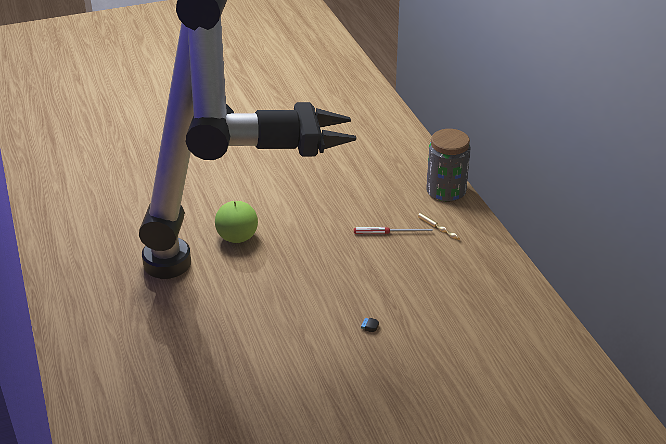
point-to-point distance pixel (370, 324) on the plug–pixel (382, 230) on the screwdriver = 0.8ft
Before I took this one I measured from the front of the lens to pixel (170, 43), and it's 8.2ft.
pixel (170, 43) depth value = 8.2ft
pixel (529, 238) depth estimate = 8.1ft
